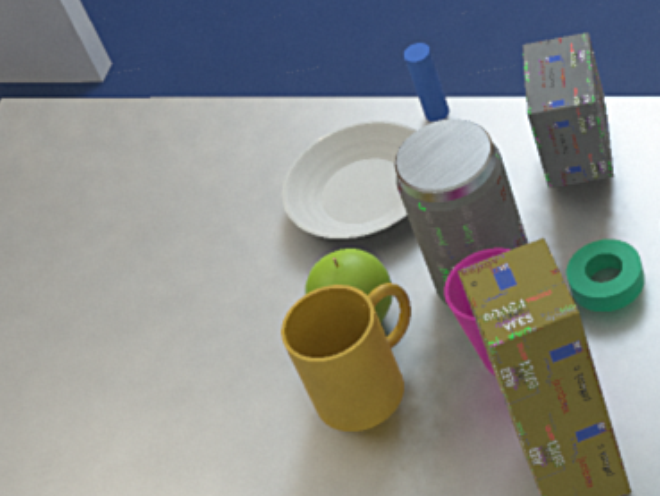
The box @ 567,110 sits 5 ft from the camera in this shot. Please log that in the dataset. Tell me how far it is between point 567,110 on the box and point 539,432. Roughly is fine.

1 ft

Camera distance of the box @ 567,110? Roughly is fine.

5 ft

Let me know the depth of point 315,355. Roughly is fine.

5 ft

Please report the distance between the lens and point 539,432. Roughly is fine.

4 ft

